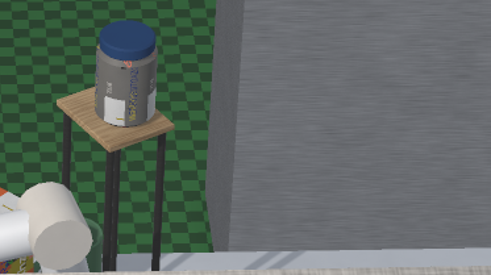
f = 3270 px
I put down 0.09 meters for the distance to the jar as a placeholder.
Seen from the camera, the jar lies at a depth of 3.44 meters.
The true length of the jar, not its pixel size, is 0.11 meters.
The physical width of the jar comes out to 0.06 meters.
